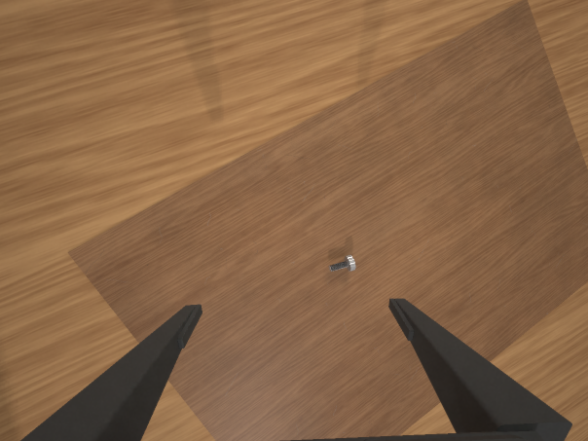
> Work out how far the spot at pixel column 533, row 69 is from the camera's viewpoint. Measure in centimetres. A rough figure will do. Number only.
24
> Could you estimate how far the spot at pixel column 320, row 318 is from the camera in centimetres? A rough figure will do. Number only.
22
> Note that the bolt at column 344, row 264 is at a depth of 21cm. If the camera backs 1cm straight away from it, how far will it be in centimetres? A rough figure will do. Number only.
22
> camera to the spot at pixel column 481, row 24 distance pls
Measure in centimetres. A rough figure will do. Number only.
22
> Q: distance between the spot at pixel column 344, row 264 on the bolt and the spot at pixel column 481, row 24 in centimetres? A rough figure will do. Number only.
28
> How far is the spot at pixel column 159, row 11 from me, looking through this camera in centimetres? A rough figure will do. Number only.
18
